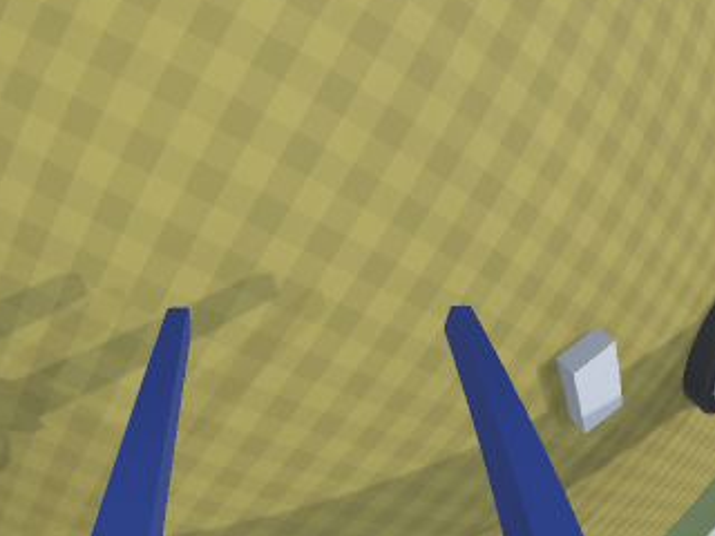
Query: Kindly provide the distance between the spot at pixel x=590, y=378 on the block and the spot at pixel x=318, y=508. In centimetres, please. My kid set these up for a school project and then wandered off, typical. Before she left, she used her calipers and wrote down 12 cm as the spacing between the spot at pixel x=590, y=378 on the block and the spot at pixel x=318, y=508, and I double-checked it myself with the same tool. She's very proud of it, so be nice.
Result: I get 12 cm.
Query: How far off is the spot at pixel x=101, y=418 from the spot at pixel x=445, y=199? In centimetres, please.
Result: Straight line: 13.1 cm.
